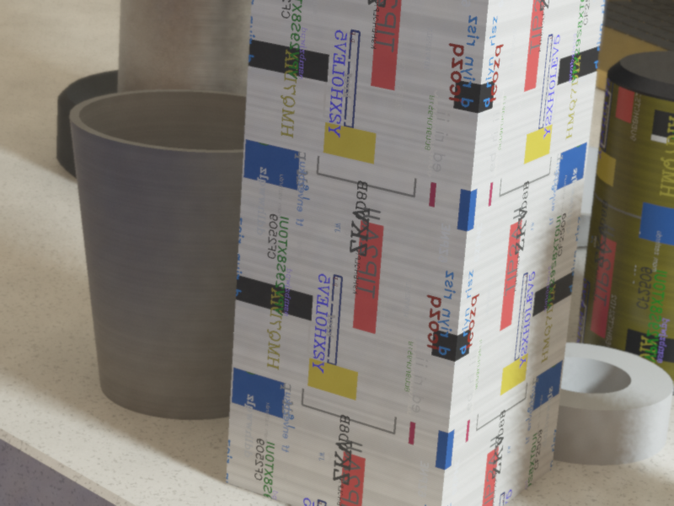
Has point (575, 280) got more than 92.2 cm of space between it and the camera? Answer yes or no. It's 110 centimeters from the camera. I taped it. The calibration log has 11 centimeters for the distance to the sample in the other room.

Yes.

